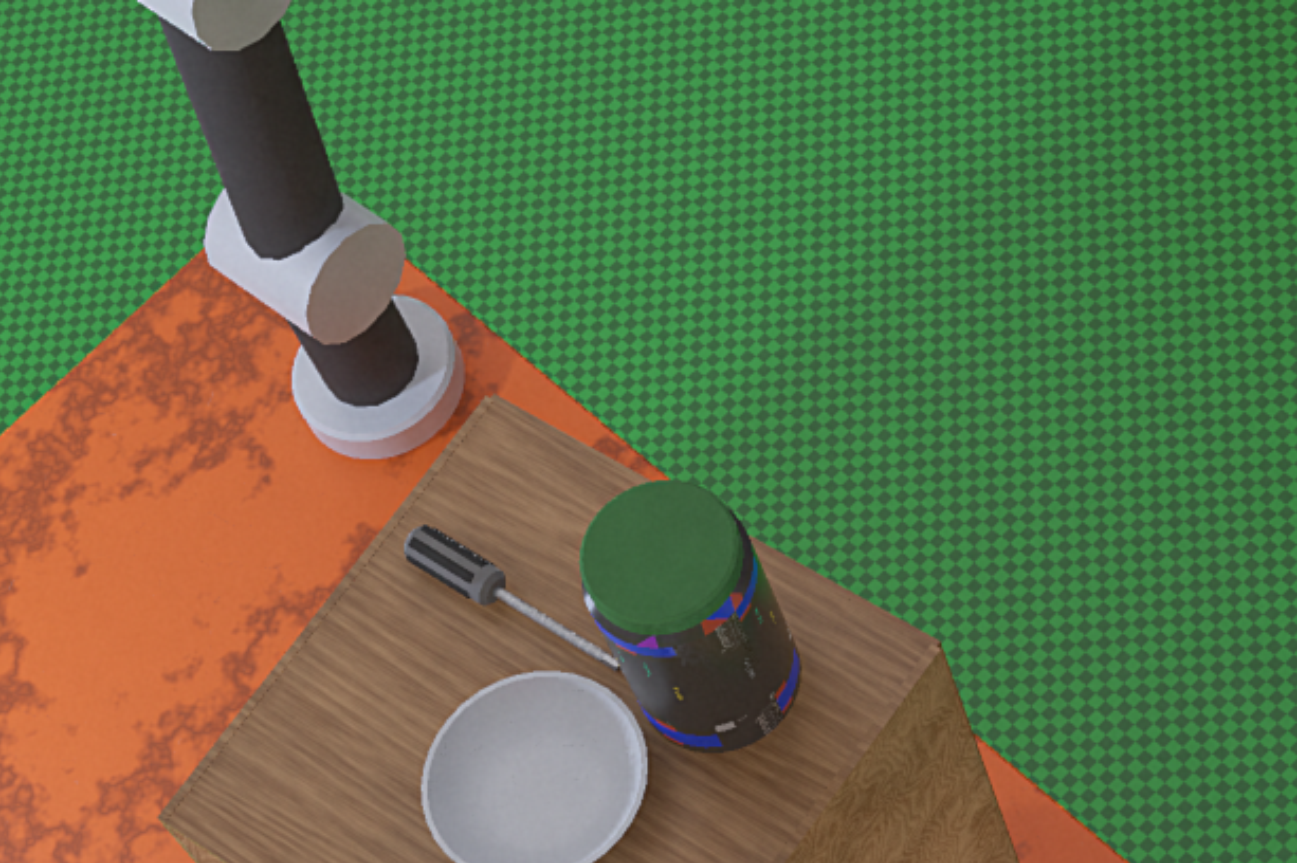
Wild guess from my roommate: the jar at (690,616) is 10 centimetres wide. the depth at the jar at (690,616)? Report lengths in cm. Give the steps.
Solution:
Physical span ≈ 8.1 cm
Edge pixels: (614, 656), (765, 576)
Apparent span = √((765 − 614)² + (656 − 576)²) = 171 px
Focal length ≈ 3680 px
Depth = focal length × physical span ÷ apparent span = 3680 × 8.1 ÷ 171 = 174.3 cm
